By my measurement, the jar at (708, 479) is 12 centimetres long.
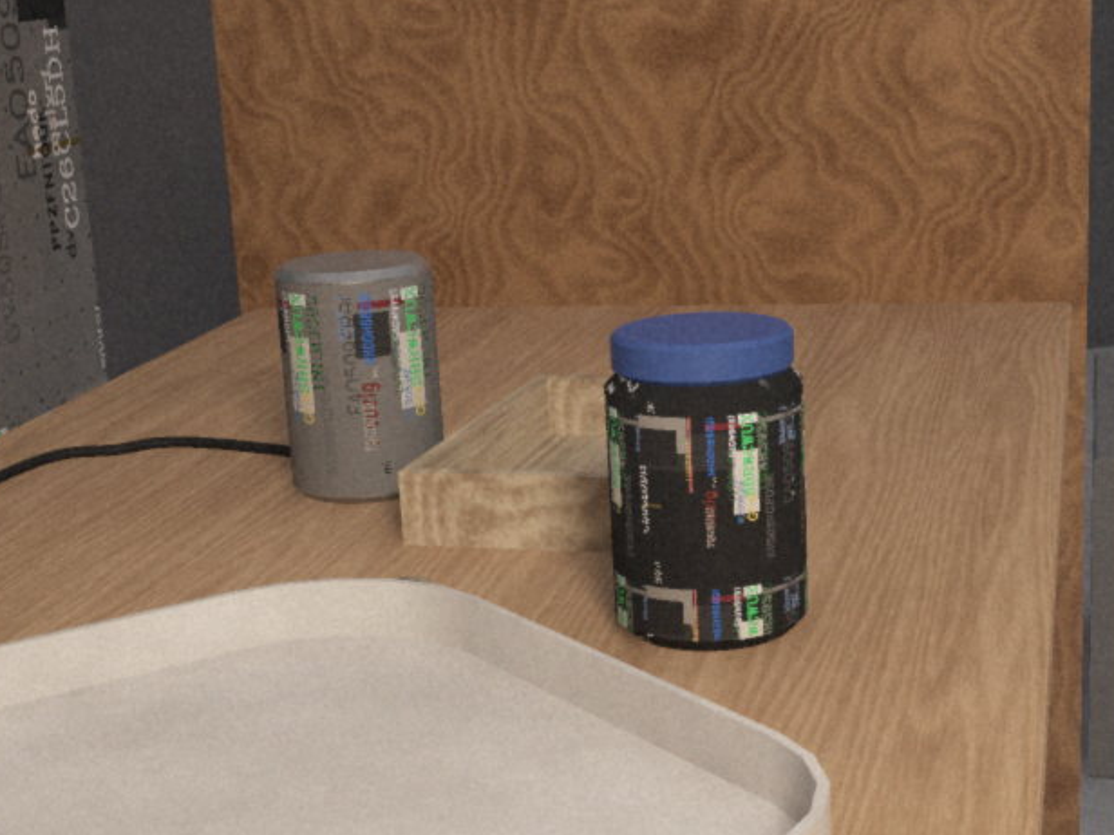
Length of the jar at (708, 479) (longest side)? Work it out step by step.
True size = 12.0 cm (as stated)
There's nothing to calculate: the length is 12.0 cm.
